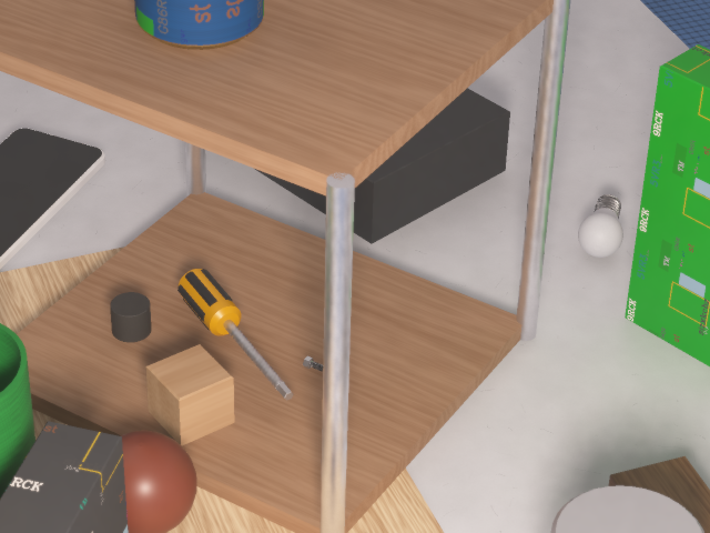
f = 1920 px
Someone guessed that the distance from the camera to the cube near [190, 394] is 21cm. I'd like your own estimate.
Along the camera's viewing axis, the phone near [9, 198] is 127cm out.
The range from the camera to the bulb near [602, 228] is 122cm.
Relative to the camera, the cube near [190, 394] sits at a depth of 105cm.
